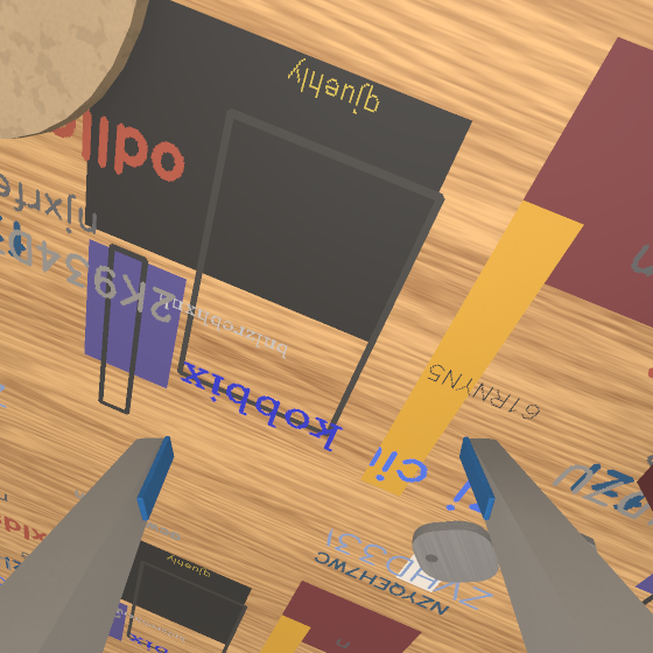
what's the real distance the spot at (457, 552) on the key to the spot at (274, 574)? 7.7 centimeters.
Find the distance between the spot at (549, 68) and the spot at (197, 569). 20.8 centimeters.
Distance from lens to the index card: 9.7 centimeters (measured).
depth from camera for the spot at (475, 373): 11.1 centimeters.
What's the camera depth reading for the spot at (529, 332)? 10.2 centimeters.
